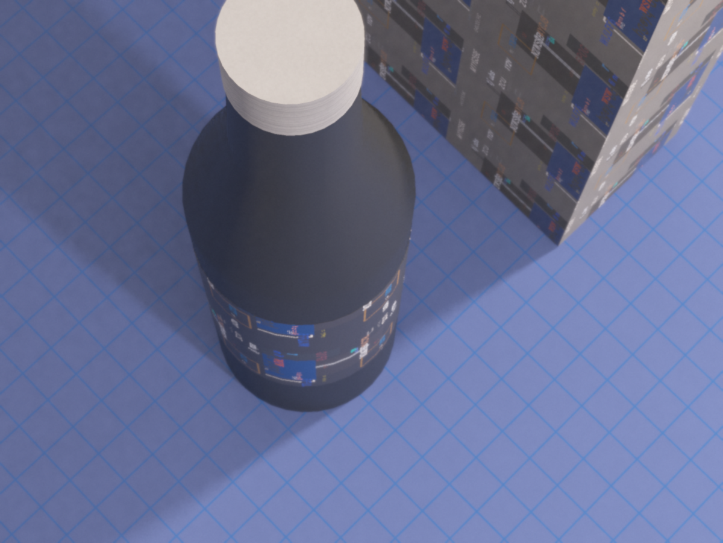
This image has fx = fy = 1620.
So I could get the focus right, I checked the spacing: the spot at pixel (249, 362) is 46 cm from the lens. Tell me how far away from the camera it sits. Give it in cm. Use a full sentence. Along the camera's viewing axis, the spot at pixel (249, 362) is 46 cm out.
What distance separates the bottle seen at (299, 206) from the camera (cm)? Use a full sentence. The bottle seen at (299, 206) has a depth from the camera of 35.2 cm.
